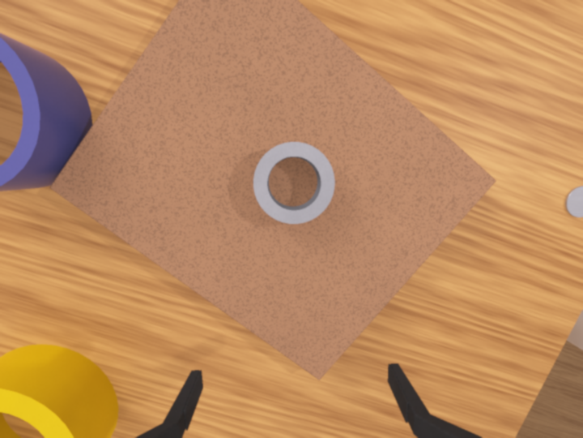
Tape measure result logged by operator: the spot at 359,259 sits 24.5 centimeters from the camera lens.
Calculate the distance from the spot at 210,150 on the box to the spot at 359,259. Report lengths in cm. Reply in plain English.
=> Straight line: 14.1 centimeters.
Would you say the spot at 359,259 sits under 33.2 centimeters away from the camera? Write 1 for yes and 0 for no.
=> 1
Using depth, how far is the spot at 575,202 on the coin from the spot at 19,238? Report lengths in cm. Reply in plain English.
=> It comes to 47.5 centimeters.
